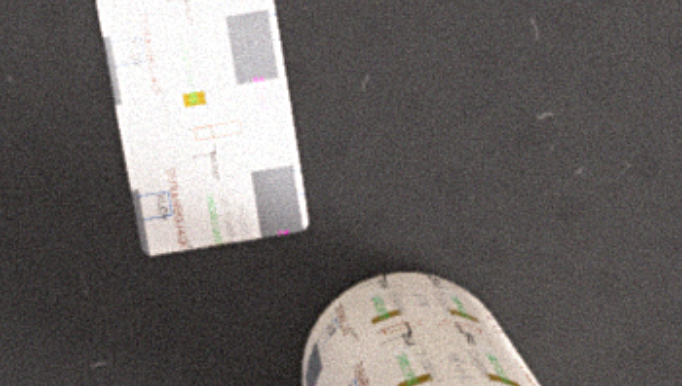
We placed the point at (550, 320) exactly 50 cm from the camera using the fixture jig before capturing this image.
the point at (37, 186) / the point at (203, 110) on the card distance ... 7 cm
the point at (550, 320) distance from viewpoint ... 50 cm
